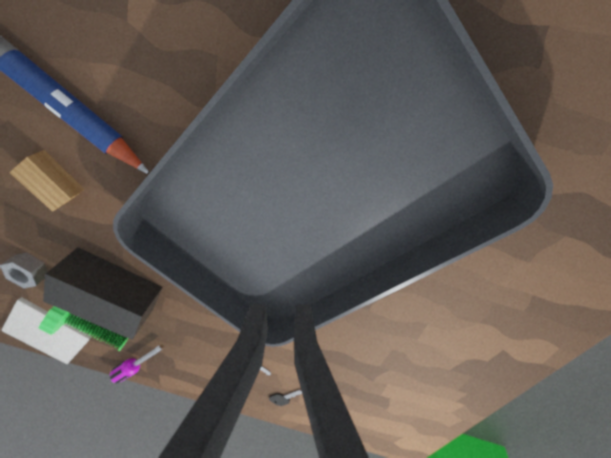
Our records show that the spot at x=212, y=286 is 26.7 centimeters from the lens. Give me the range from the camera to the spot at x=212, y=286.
The depth is 26.7 centimeters.
